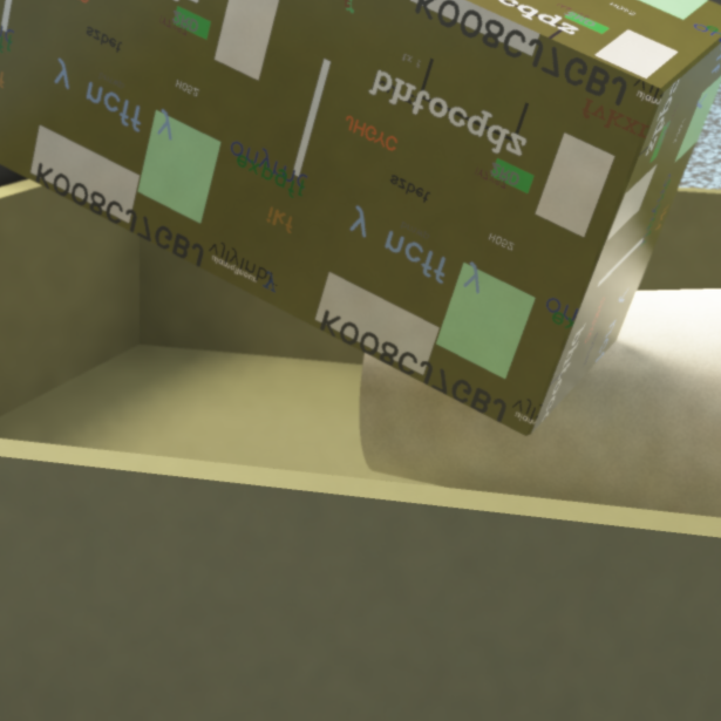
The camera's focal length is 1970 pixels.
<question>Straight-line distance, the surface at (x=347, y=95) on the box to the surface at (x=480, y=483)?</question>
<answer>12.9 centimetres</answer>
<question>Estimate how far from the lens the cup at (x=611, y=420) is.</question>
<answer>50.5 centimetres</answer>
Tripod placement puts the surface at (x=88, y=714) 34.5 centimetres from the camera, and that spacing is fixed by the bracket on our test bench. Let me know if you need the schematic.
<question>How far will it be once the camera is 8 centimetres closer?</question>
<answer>26.5 centimetres</answer>
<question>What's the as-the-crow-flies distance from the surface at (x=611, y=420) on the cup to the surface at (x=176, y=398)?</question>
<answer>21.3 centimetres</answer>
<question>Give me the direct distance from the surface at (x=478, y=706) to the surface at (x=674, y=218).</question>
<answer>39.1 centimetres</answer>
